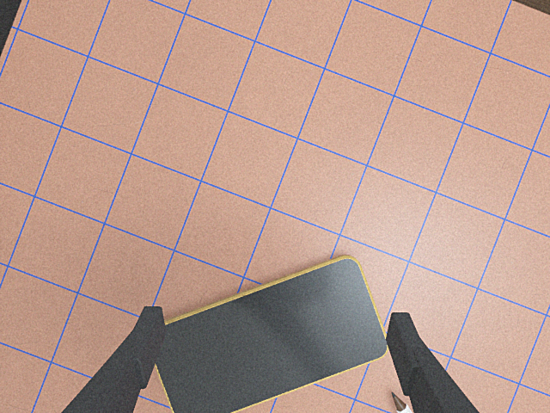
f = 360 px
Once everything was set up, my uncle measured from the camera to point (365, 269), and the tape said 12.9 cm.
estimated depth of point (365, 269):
12.9 cm.
